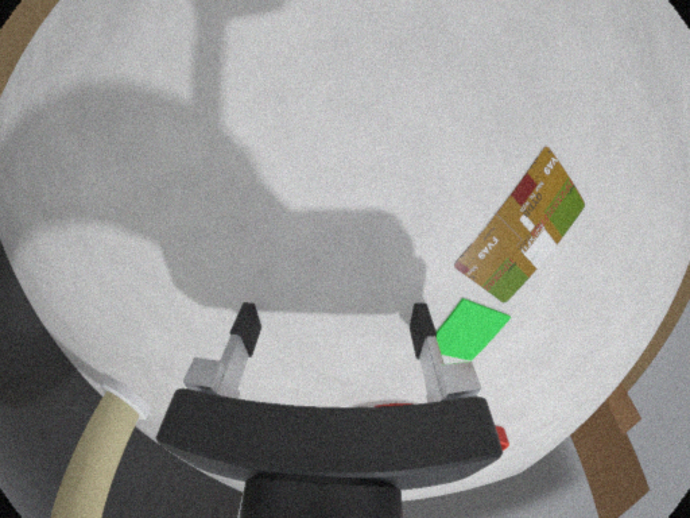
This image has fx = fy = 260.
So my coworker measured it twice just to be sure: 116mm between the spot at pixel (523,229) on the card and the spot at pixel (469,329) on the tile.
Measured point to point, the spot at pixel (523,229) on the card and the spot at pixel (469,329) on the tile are 116mm apart.
